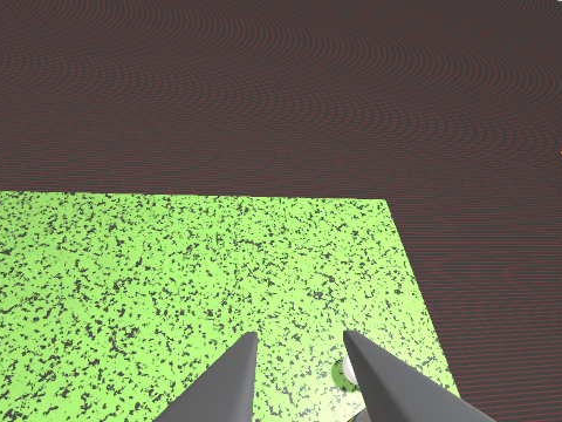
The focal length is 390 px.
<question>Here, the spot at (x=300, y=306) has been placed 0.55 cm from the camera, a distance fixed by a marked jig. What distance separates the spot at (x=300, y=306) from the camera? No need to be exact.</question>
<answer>Roughly 0.55 m. The 0.55 cm figure must have the wrong number or unit.</answer>
